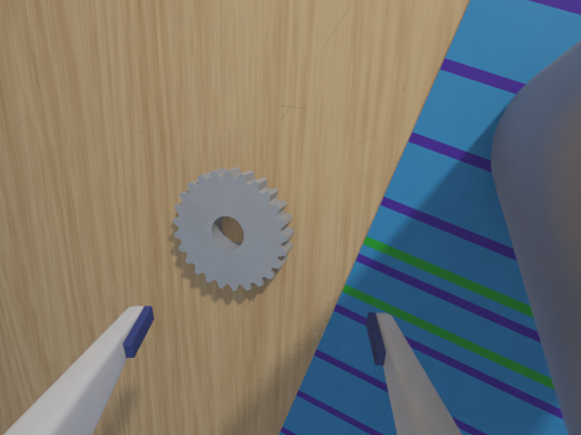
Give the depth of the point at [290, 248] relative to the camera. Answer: The depth of the point at [290, 248] is 15.2 cm.
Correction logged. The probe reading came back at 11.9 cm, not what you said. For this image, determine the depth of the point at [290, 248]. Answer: The distance between the lens and the point at [290, 248] is 11.9 cm.
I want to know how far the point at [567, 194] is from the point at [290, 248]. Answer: The Euclidean distance from the point at [567, 194] to the point at [290, 248] measures 9.6 cm.
